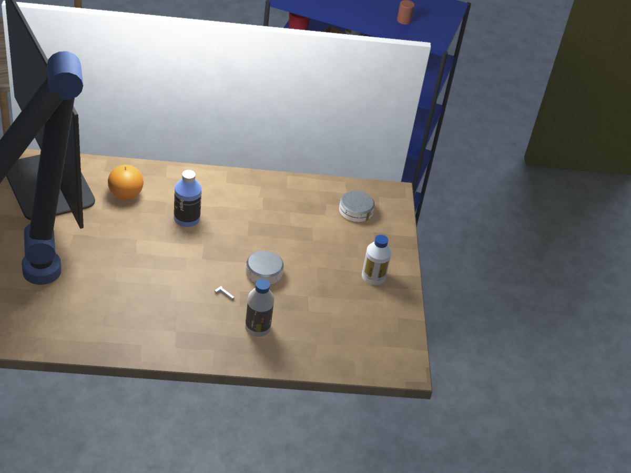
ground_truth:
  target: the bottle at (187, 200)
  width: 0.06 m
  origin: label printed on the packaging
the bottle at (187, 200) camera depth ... 2.42 m.
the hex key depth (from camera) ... 2.33 m.
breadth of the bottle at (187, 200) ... 0.06 m.
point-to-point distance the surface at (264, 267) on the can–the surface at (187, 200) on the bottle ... 0.24 m.
